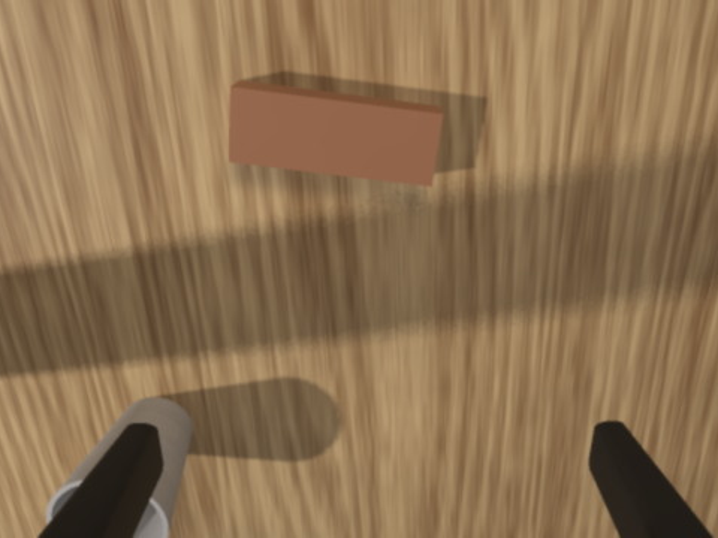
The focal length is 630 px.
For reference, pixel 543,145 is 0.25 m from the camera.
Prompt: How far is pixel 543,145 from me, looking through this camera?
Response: 0.25 m

